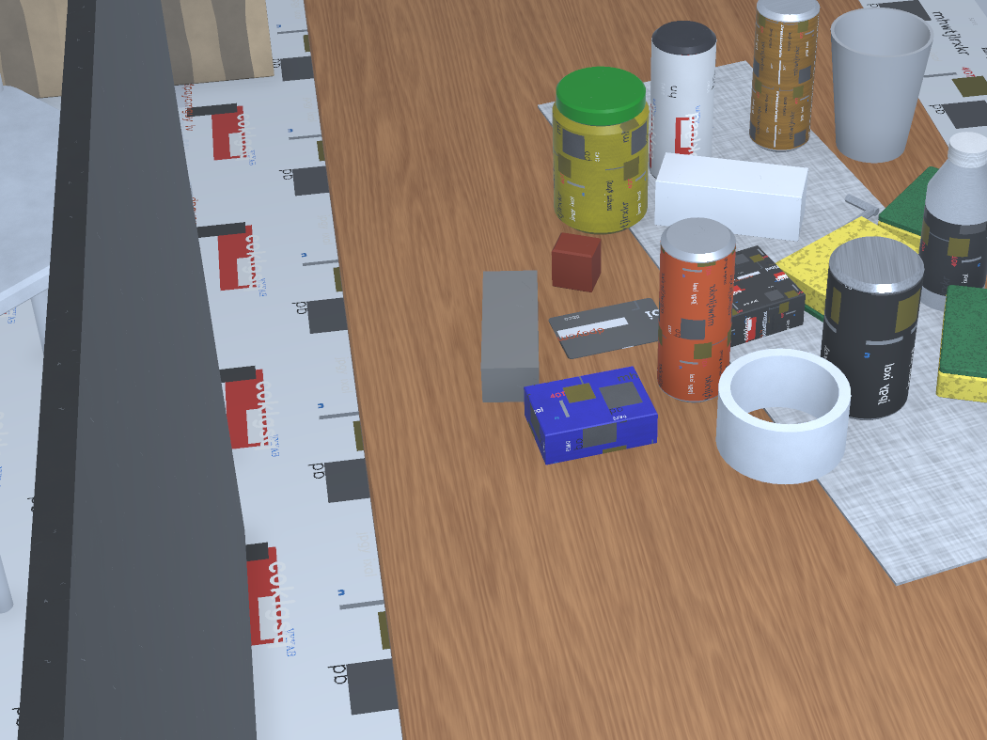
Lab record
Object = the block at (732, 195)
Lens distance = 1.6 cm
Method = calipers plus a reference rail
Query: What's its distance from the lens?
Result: It looks closer to 1.6 m, so I'd double-check that 1.6 cm.
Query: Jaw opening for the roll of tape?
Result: about 0.1 m
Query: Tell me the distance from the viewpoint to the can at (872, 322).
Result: about 1.3 m
